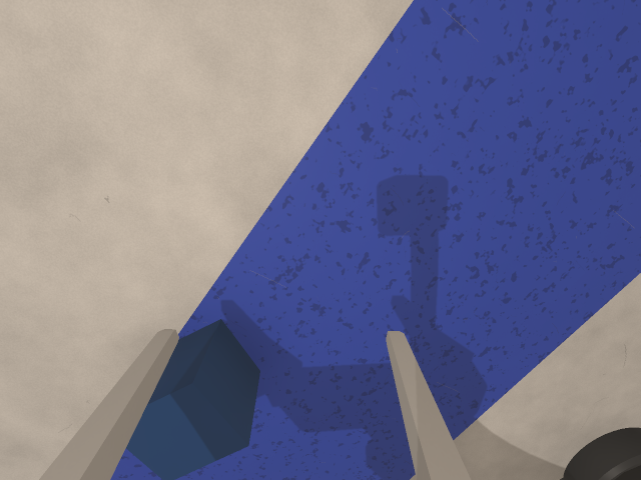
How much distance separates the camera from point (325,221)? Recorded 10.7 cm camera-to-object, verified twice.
It's 10.7 cm away.

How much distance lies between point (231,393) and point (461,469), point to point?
7.9 cm

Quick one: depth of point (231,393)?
Depth: 9.9 cm.

